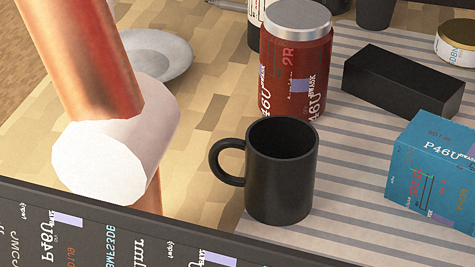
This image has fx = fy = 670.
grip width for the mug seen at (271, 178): 10.6 cm
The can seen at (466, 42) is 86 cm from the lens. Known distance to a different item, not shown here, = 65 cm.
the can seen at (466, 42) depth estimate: 86 cm
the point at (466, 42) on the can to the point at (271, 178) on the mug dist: 39.3 cm
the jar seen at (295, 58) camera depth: 70.2 cm
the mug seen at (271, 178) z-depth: 59.9 cm
